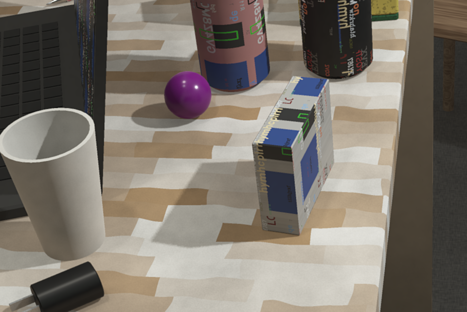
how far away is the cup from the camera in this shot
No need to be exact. Measured from the camera, the cup is 0.64 m away.
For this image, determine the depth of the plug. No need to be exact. In camera coordinates, the plug has a depth of 0.64 m.
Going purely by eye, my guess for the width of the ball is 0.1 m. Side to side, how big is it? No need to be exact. Width-wise, the ball comes in at 0.04 m.
